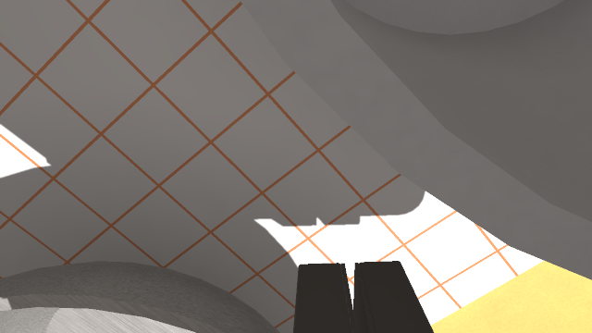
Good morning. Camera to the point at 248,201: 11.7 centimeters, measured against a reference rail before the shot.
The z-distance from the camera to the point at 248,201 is 11.7 centimeters.
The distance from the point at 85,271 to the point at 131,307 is 1.6 centimeters.
